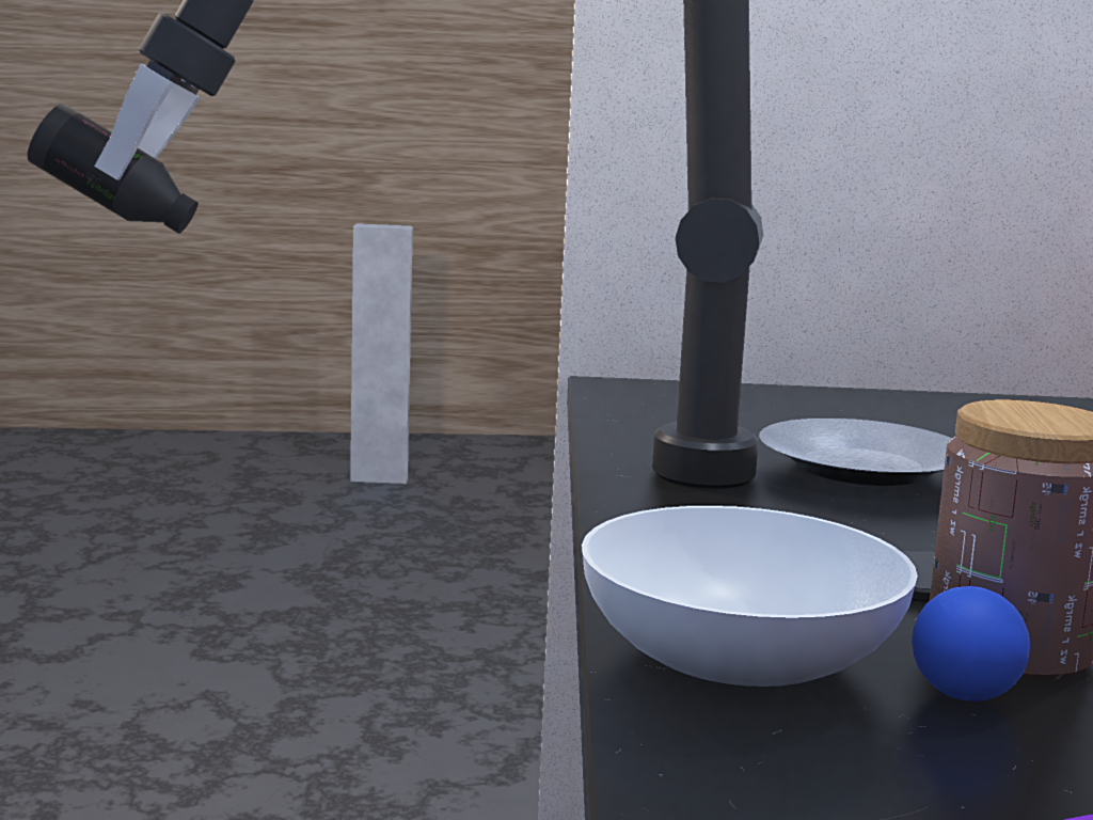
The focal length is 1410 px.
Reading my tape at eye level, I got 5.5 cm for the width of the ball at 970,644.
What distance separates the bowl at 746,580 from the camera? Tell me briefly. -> 80.4 cm.
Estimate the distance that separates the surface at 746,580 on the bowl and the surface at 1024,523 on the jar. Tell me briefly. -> Straight line: 16.3 cm.
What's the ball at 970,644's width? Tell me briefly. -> 5.5 cm
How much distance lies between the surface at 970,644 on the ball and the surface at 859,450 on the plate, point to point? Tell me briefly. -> Straight line: 50.2 cm.
